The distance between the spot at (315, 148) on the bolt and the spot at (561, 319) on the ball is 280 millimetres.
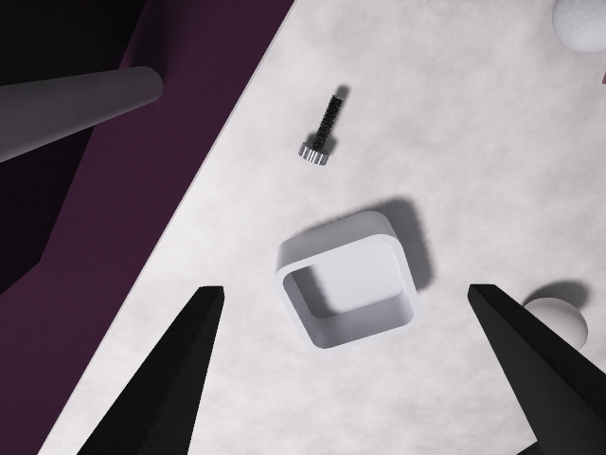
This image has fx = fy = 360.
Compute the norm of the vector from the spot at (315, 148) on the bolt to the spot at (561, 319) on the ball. 280 millimetres.
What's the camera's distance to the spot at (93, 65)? 826 millimetres.
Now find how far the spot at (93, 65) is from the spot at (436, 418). 979 millimetres.
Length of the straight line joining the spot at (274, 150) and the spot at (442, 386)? 353 millimetres.
